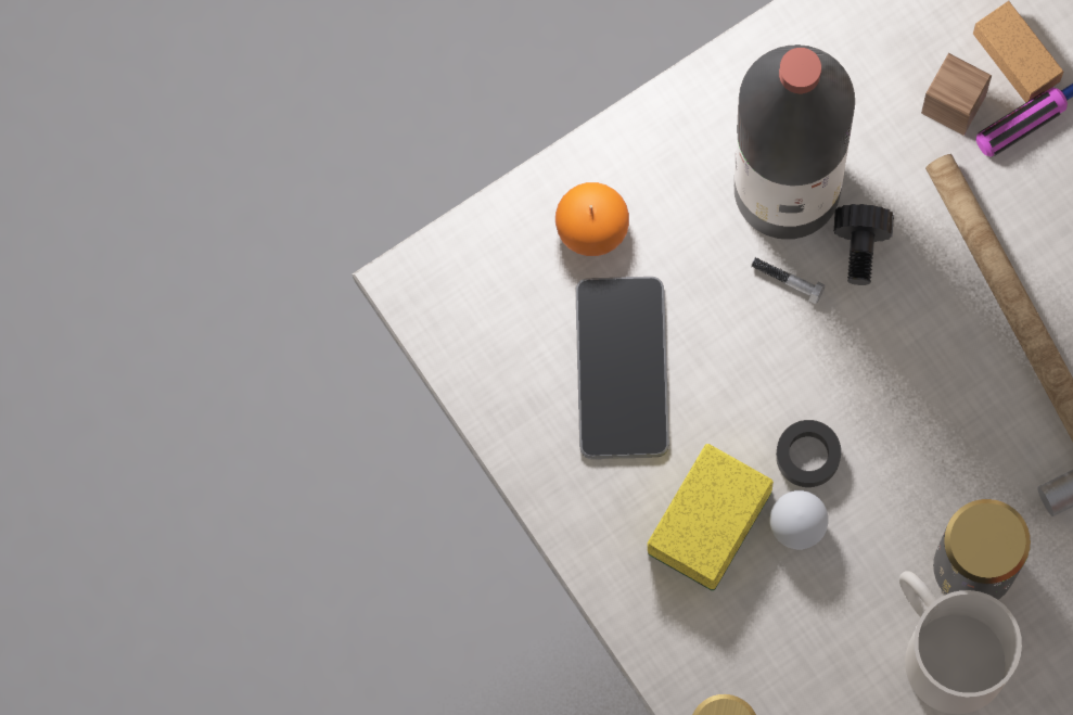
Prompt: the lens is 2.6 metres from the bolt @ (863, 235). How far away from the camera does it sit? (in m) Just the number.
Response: 2.6

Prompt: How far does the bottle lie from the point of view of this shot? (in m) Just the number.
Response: 2.4

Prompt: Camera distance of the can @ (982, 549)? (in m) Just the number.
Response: 2.46

